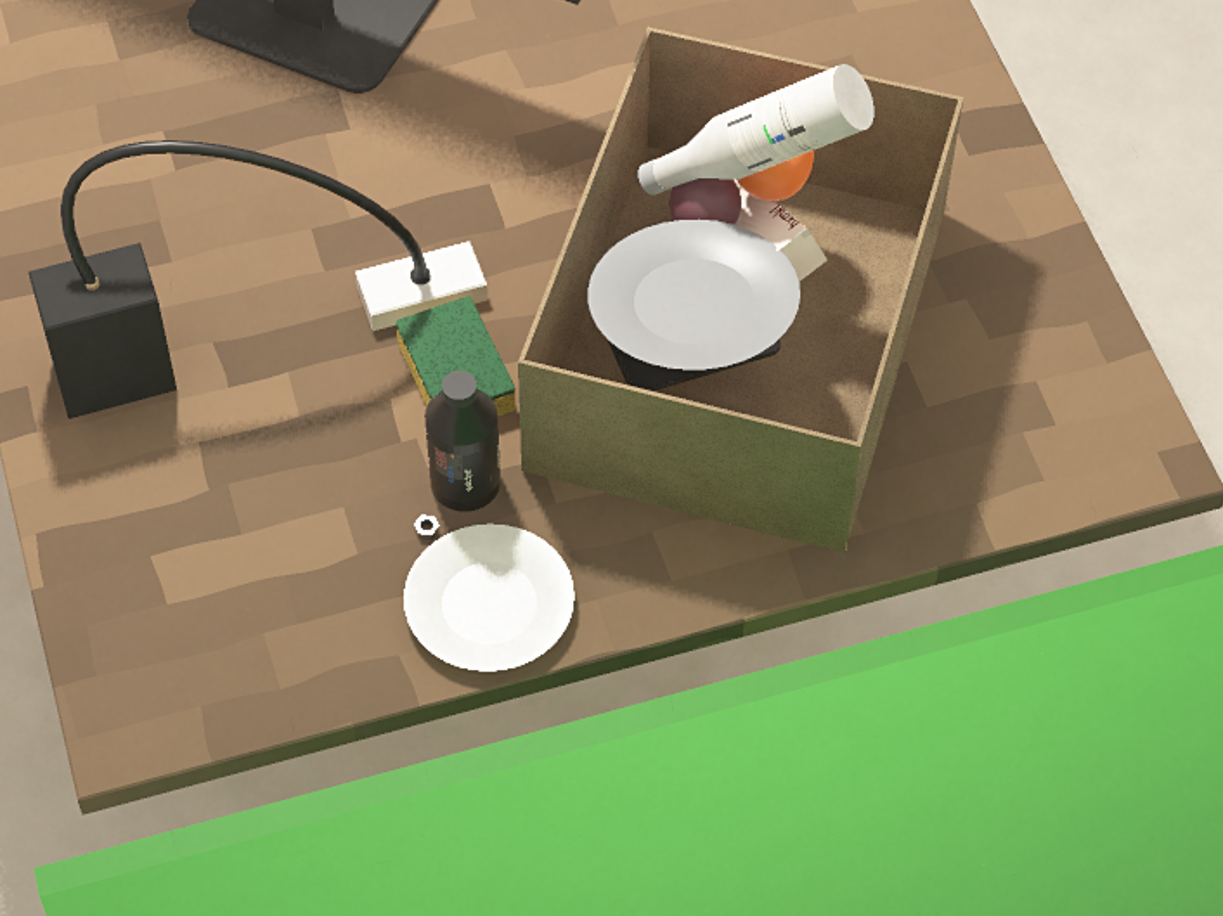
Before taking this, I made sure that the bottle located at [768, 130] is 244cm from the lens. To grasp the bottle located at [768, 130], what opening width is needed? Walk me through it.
Distance from the camera ≈ 244.0 cm (your figure)
Endpoints: (743, 107), (766, 166)
Size in the image = sqrt((766 - 743)^2 + (166 - 107)^2) = 63 px
Focal length ≈ 2780 px
Actual size = distance from the camera * size in the image / focal length = 244.0 * 63 / 2780 = 5.5 cm
